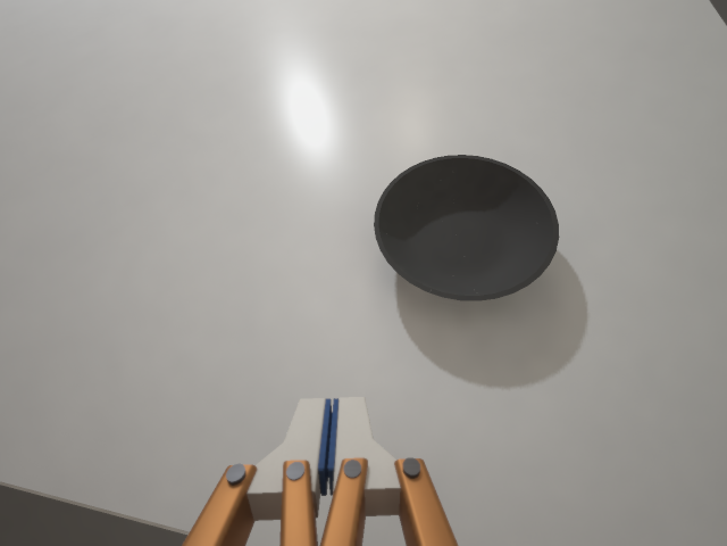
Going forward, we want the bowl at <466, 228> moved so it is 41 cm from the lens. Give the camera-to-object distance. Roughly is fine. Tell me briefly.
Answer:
20 cm, roughly.
